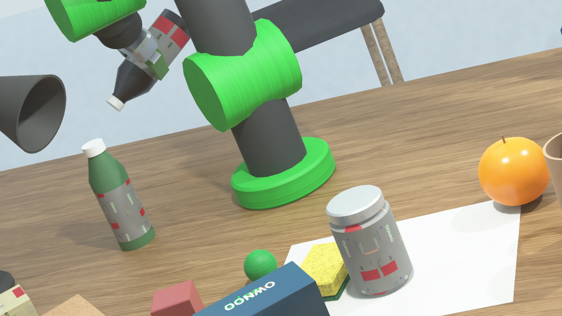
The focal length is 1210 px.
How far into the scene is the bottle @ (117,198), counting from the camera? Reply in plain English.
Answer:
It's about 1.63 m away.
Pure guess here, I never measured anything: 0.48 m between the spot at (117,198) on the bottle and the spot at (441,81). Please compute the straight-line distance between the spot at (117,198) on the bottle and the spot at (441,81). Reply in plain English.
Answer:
roughly 0.51 m
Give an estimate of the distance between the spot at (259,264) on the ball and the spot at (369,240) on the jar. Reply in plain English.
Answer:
Looks like 0.18 m.
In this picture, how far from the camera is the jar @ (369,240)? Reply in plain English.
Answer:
It's roughly 1.27 m from the lens.
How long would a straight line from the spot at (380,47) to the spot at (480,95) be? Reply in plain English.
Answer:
Roughly 1.29 m.
